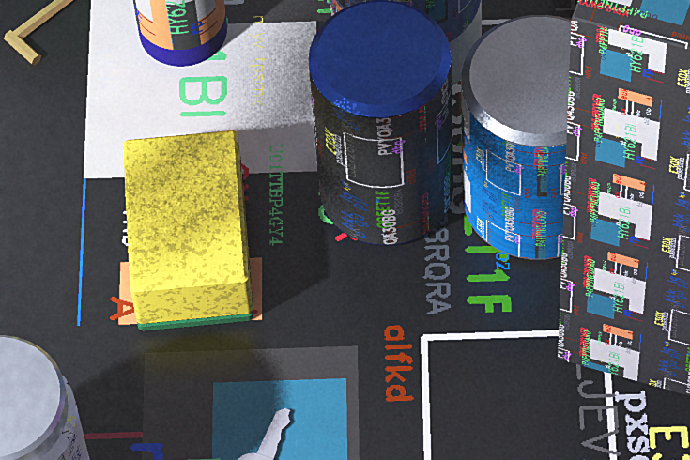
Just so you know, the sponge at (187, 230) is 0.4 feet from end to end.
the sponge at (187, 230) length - 0.4 feet
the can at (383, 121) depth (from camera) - 5.9 feet
